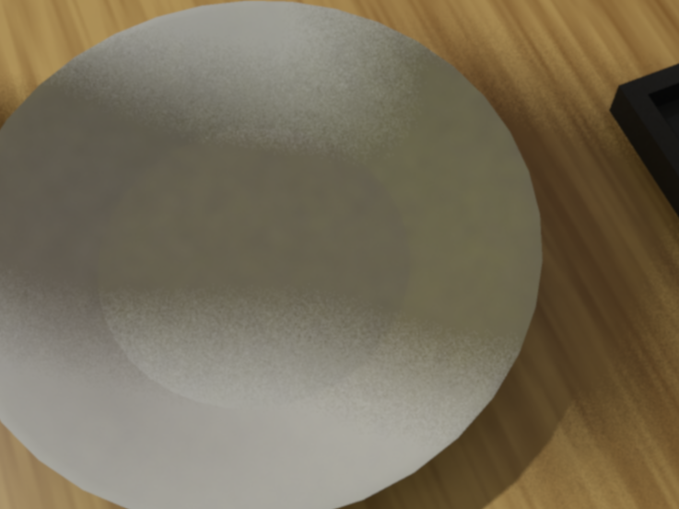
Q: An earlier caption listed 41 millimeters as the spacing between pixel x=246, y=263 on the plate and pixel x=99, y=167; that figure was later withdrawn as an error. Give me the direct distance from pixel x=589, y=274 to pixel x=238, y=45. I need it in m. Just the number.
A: 0.13
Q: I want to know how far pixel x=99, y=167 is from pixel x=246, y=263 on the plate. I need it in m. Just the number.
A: 0.055
